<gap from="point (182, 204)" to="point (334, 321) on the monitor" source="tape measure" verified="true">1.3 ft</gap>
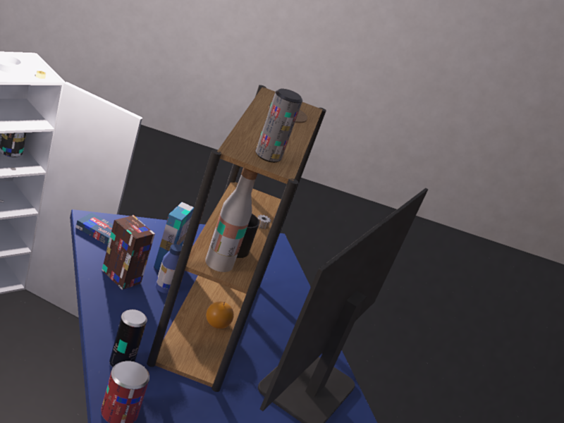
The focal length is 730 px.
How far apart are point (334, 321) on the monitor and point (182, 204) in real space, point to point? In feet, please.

1.3 ft

